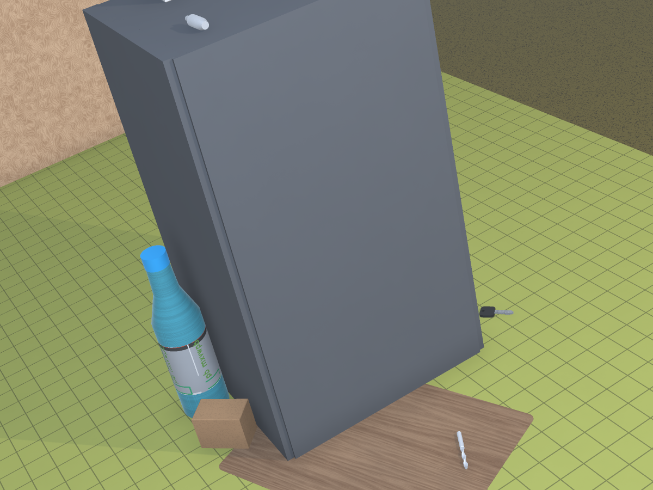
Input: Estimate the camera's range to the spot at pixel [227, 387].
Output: 50.9 in
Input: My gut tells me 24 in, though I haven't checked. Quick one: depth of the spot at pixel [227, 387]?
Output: 50.9 in
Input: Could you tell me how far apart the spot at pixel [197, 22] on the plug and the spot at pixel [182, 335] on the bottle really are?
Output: 15.9 in
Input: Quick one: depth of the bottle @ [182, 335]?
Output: 47.1 in
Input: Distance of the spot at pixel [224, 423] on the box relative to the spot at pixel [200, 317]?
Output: 5.1 in
